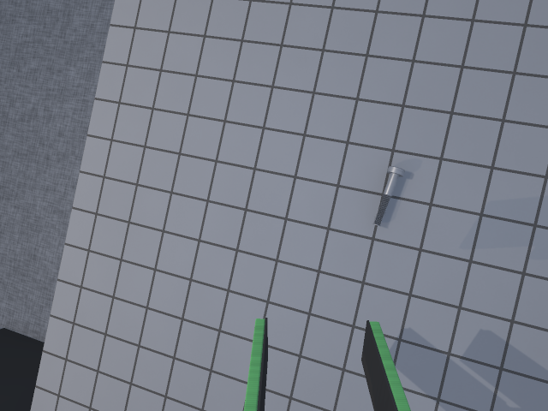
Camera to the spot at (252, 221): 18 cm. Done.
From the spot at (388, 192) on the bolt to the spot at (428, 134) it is 3.7 cm.
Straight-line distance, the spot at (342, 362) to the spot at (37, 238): 155.7 cm.
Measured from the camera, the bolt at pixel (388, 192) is 16 cm away.
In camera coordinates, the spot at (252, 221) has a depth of 18 cm.
